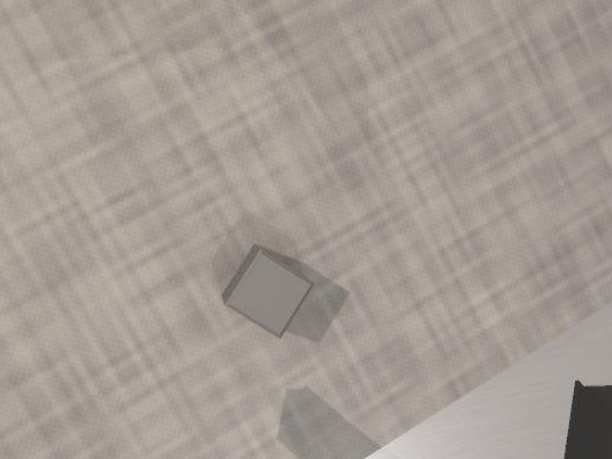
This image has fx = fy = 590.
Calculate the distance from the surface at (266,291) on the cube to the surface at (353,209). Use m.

about 0.042 m

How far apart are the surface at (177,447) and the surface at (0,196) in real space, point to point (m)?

about 0.091 m

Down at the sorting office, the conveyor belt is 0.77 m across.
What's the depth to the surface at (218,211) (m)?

about 0.178 m

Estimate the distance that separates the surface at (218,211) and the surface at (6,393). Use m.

about 0.08 m

